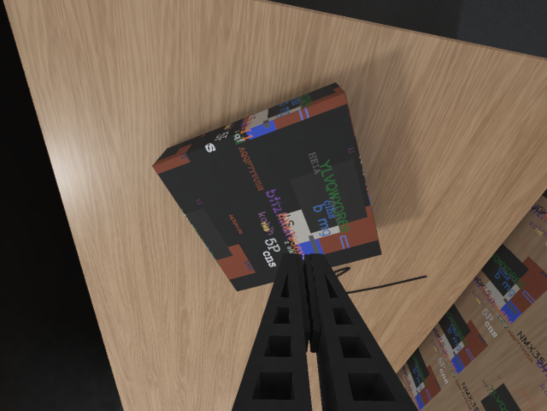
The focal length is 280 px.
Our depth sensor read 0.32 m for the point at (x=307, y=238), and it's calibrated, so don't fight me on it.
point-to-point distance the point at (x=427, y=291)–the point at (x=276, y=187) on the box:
0.322 m
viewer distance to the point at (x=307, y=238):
0.32 m
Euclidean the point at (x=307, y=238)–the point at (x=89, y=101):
0.269 m
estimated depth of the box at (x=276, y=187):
0.284 m
